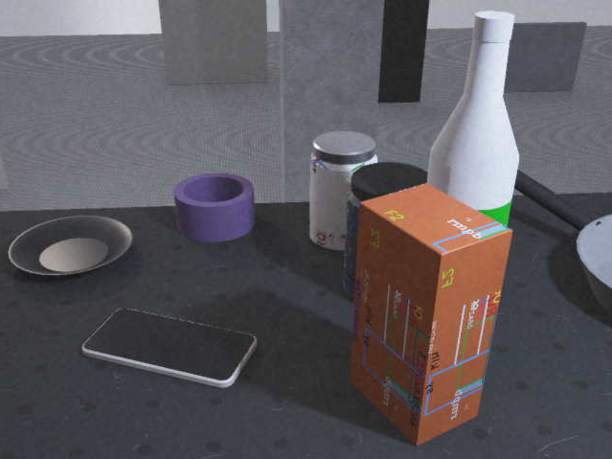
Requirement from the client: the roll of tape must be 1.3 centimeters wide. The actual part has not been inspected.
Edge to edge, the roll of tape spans 9.7 centimeters.
